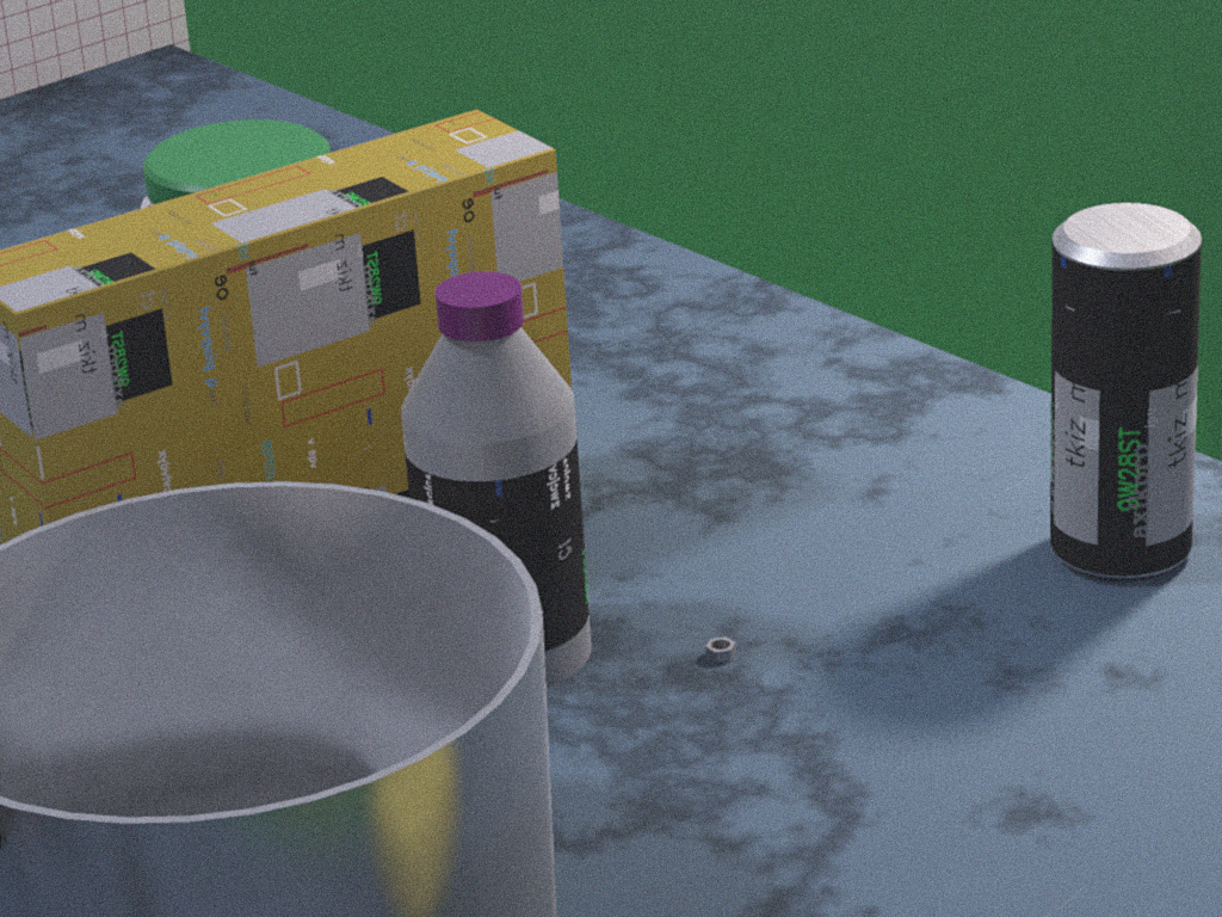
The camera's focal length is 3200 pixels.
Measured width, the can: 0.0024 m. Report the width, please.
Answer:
0.0024 m can't be right. It looks like about 0.05 m.
